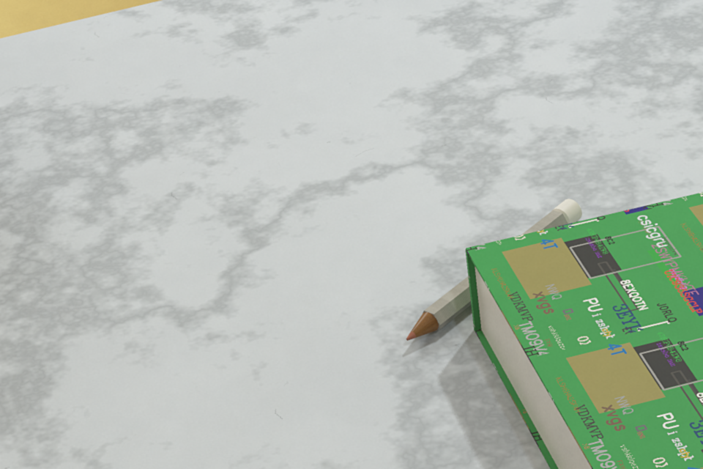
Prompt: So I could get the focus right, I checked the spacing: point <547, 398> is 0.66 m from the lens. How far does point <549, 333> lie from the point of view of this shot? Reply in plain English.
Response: That's 0.672 m.

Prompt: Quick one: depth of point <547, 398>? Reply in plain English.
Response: 0.66 m from the camera.

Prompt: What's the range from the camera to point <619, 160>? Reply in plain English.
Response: The camera is 0.818 m from point <619, 160>.

